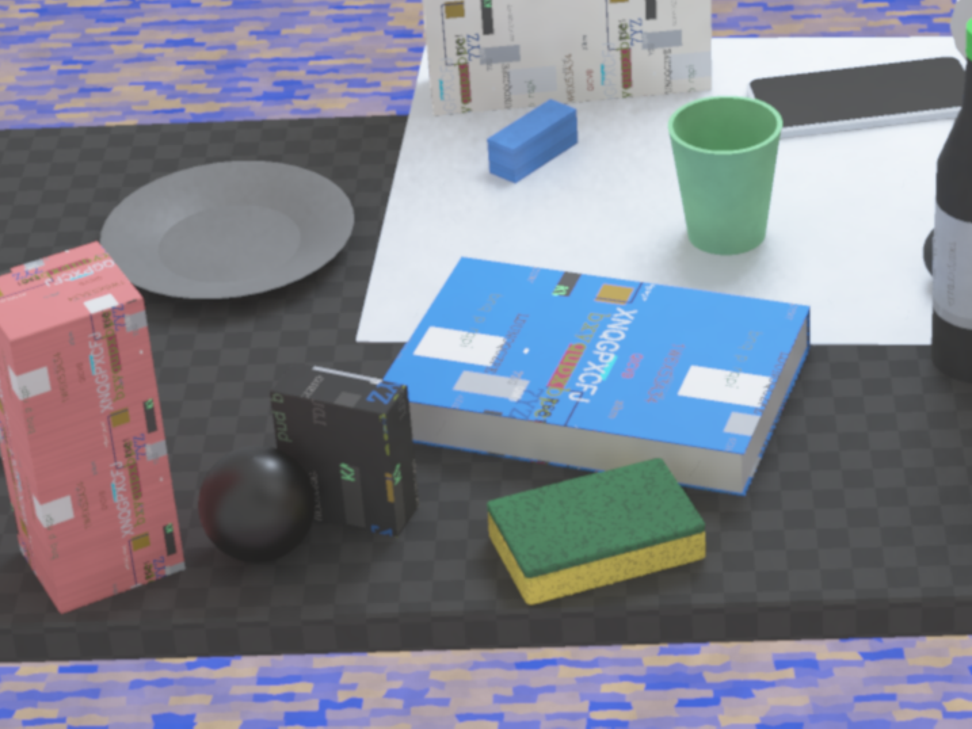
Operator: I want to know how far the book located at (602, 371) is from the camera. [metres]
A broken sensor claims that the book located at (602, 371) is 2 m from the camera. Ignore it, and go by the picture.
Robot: About 1.76 m from the camera.
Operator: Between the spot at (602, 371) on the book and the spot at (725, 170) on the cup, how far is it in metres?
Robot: Just about 0.18 m.
